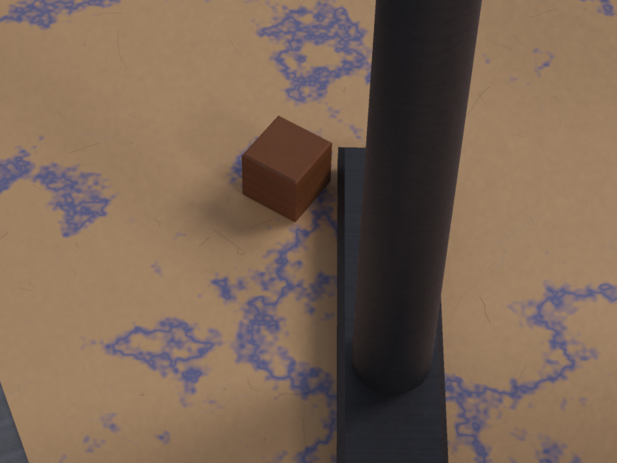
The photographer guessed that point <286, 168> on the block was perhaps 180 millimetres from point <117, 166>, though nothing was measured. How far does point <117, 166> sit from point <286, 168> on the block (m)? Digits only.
0.059

